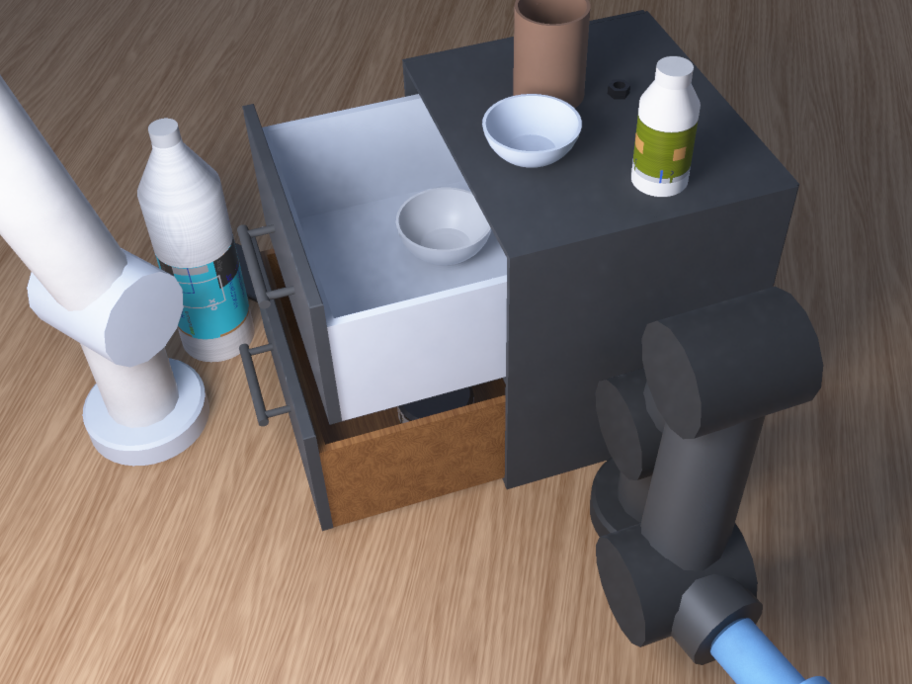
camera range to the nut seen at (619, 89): 106.8 centimeters.
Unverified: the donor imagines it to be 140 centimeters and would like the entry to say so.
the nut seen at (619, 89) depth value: 106.8 centimeters.
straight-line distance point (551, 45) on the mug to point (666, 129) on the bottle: 15.4 centimeters.
